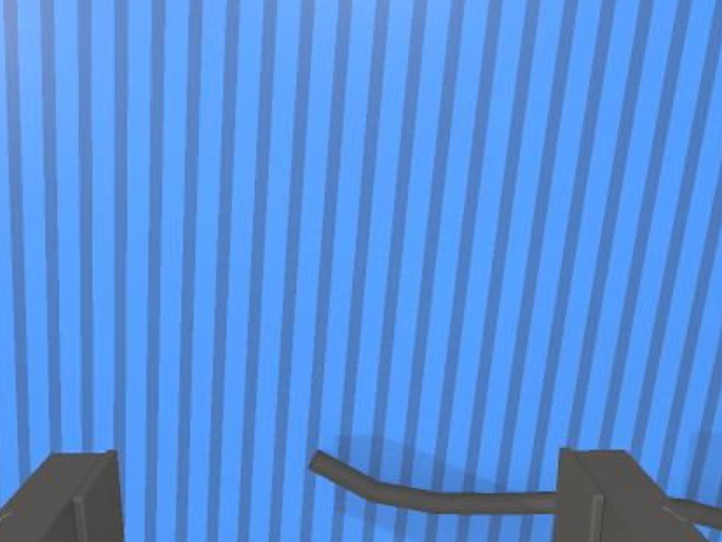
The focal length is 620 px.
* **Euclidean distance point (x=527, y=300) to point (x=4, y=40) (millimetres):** 151
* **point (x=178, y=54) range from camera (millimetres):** 154
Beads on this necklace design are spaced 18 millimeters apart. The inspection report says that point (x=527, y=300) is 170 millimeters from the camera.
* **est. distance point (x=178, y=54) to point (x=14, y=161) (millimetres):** 52
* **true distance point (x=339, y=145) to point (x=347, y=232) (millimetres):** 23
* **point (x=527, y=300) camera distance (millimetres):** 170
